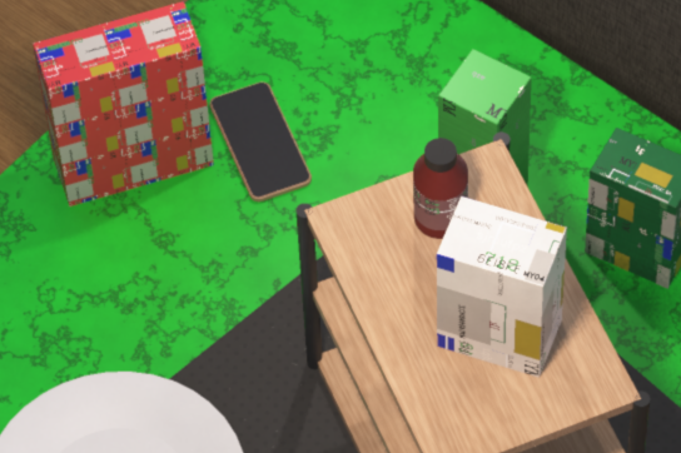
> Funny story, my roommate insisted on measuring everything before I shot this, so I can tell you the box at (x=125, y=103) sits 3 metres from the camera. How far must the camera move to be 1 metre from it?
2 metres
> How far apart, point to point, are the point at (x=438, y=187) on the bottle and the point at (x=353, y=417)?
0.3 metres
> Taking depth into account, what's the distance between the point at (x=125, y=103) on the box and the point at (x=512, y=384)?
0.5 metres
